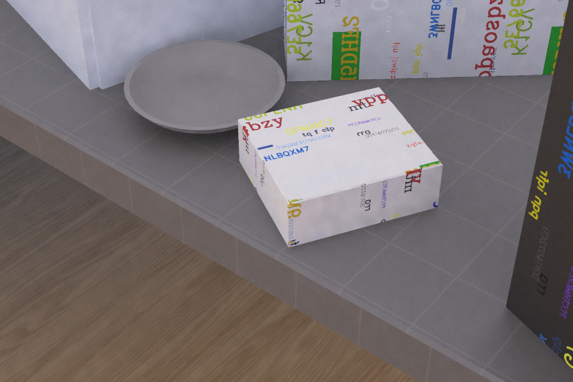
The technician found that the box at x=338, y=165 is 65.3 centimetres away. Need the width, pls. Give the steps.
Distance = 65.3 cm (as stated)
Endpoints: (253, 186), (422, 140)
Apparent span = √((422 − 253)² + (186 − 140)²) = 175 px
Focal length ≈ 990 px
Actual span = distance × apparent span ÷ focal length = 65.3 × 175 ÷ 990 = 11.5 cm
